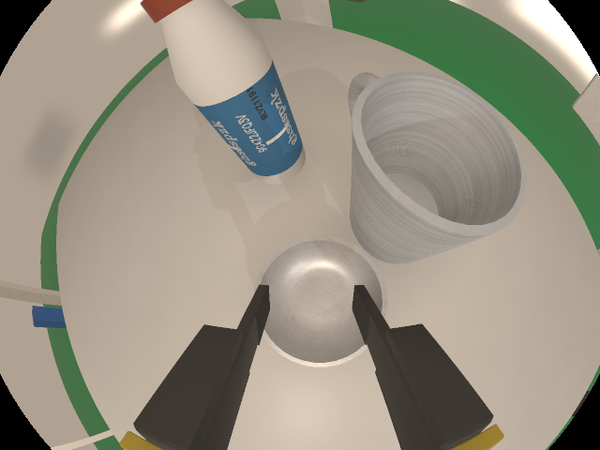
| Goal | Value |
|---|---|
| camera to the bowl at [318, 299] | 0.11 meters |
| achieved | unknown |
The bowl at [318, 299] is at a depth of 0.13 meters.
